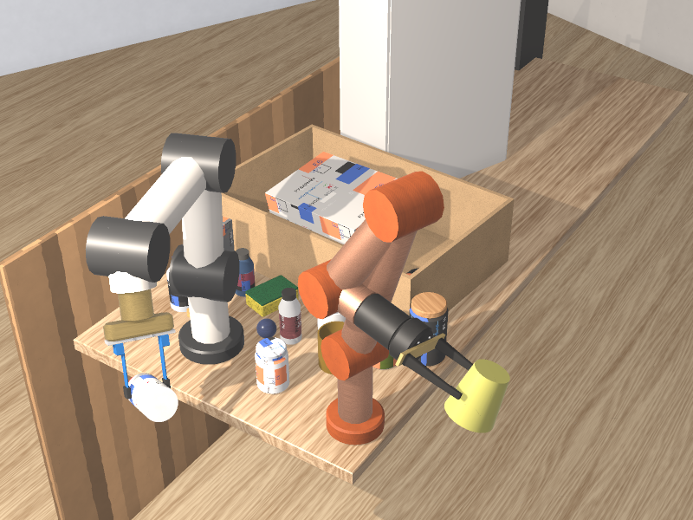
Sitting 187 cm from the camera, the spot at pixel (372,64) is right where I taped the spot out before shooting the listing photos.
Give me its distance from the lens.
187 cm
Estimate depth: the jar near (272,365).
~152 cm
